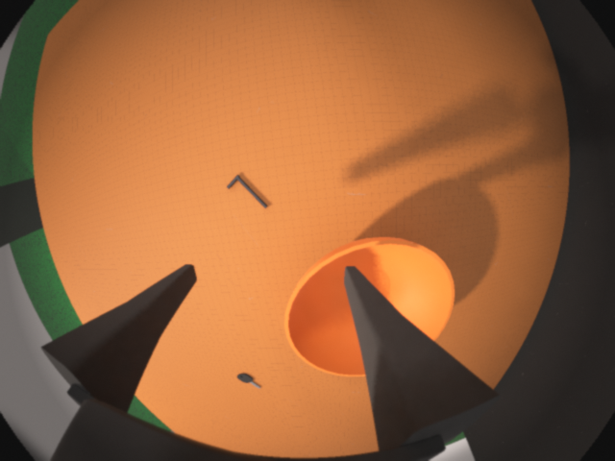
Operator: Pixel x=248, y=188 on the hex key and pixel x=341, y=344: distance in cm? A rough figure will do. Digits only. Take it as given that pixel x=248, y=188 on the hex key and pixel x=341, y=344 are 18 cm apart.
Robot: 18
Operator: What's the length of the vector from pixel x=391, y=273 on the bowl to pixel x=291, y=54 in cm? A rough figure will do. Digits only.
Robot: 23
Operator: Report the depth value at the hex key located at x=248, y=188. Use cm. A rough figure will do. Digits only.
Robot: 19
